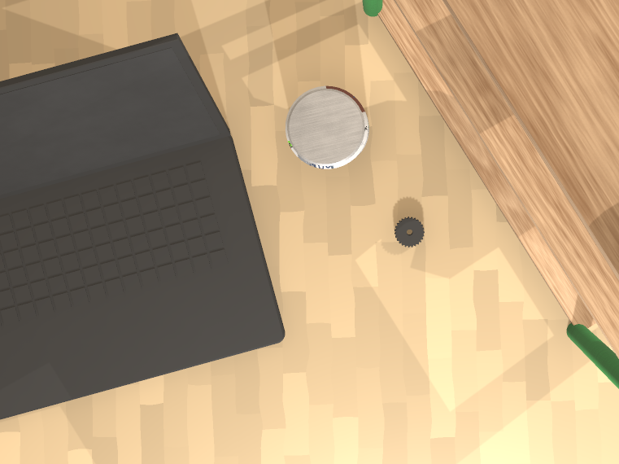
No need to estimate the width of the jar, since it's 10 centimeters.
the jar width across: 10 centimeters
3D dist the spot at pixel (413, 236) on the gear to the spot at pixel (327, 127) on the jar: 24 centimeters
